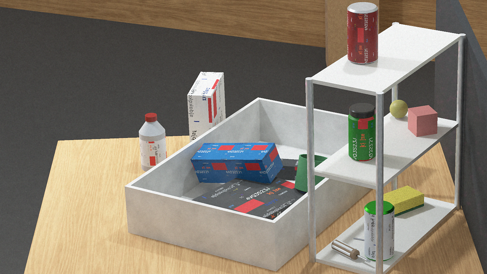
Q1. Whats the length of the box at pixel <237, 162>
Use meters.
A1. It's about 0.22 metres long.

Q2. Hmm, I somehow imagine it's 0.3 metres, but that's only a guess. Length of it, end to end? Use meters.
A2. It's 0.22 metres long.

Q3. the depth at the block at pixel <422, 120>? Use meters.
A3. Roughly 3.27 metres from the viewpoint.

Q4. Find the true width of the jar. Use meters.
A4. 0.06 metres or so.

